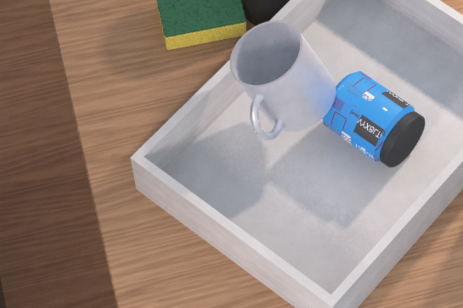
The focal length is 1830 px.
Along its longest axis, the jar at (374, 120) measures 11cm.
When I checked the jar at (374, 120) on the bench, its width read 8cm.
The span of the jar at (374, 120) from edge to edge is 8cm.
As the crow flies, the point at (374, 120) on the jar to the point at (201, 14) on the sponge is 30cm.
